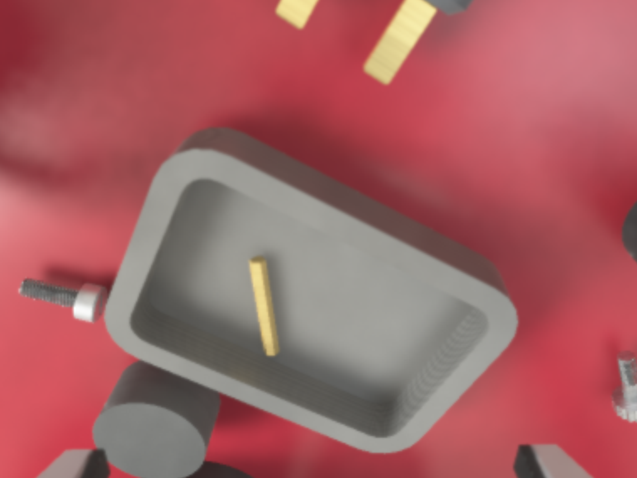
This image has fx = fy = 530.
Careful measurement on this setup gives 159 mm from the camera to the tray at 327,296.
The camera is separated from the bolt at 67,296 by 160 mm.
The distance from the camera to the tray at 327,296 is 159 mm.
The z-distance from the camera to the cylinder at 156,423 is 165 mm.
